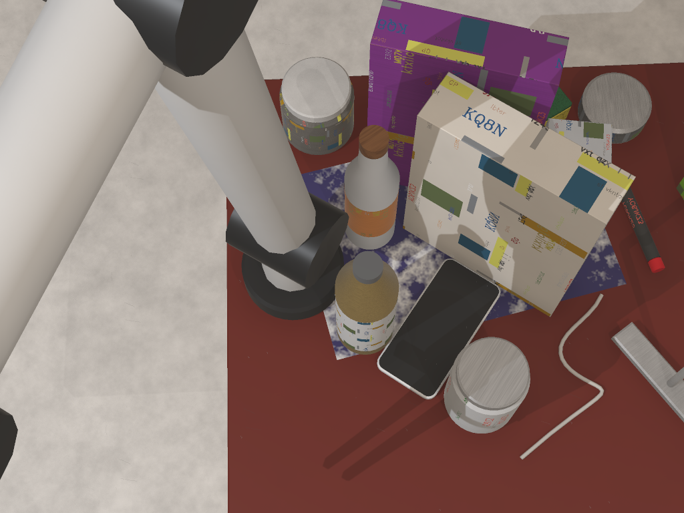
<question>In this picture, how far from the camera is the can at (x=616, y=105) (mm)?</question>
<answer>1268</answer>
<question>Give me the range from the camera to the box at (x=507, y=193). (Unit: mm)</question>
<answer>1010</answer>
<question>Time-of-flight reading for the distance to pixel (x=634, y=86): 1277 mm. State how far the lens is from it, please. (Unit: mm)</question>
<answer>1277</answer>
